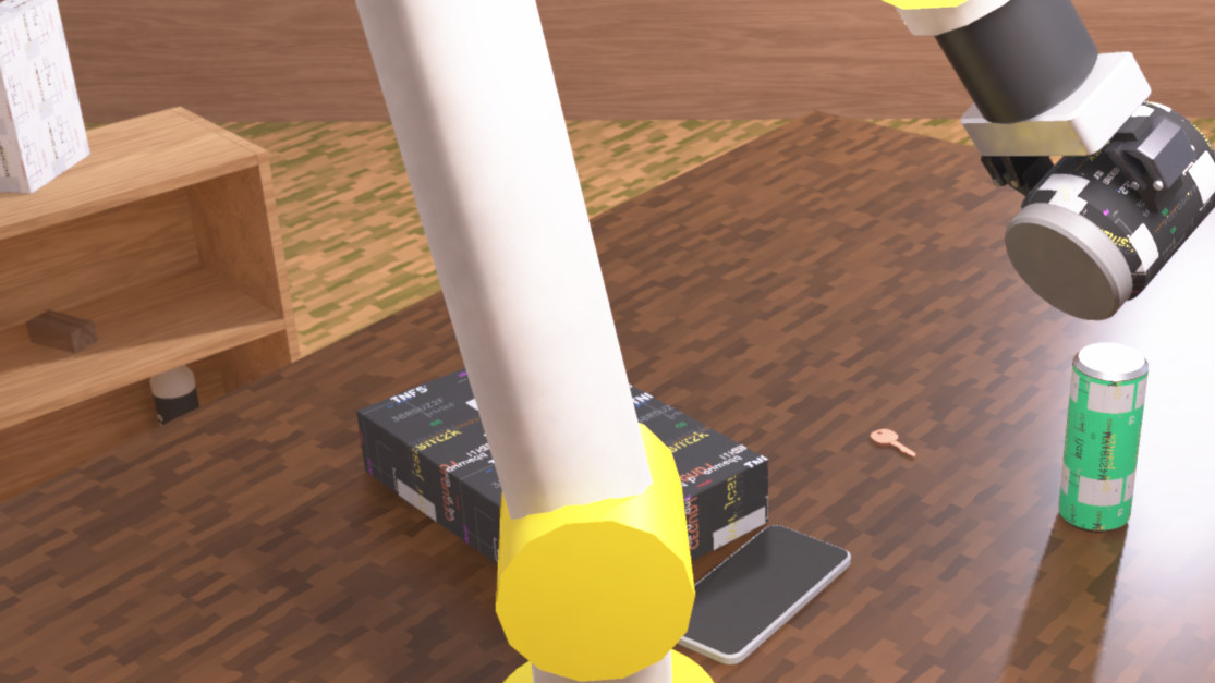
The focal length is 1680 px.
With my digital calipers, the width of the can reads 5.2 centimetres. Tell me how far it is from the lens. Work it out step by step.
Real size = 5.2 cm (from the question)
Edge pixels: (1065, 433), (1139, 442)
Size in pixels = sqrt((1139 - 1065)**2 + (442 - 433)**2) = 75 px
Depth = focal length * real size / size in pixels = 1680 * 5.2 / 75 = 116.5 cm
